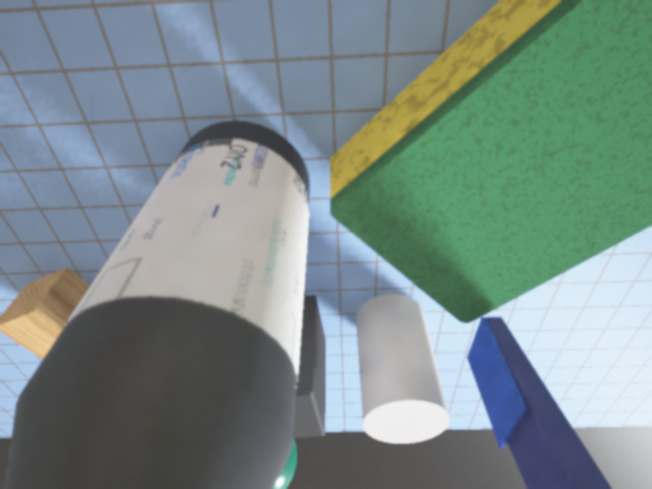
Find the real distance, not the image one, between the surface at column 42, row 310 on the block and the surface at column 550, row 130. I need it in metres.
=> About 0.189 m, straight-line.
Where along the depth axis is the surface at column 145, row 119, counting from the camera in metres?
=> Somewhere near 0.133 m.
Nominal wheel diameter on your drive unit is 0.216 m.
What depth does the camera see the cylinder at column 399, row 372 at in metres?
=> 0.153 m from the camera.
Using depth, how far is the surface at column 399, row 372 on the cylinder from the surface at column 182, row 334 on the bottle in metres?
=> My estimate is 0.108 m.
